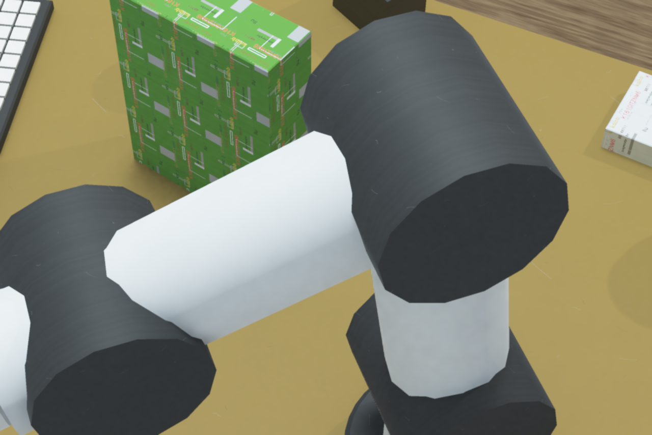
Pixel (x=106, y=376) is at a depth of 71.3 centimeters.
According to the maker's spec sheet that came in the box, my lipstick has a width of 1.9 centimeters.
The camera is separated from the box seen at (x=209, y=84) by 102.7 centimeters.
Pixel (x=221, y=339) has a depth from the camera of 106.2 centimeters.
